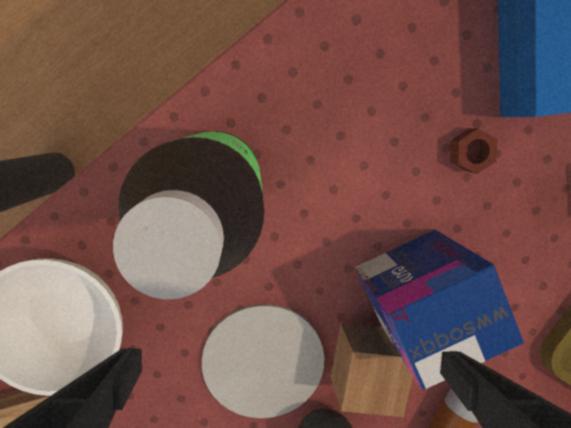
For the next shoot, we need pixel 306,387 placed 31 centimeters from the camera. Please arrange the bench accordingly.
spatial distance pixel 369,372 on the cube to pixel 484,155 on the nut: 16.1 centimeters
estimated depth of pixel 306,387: 33.8 centimeters
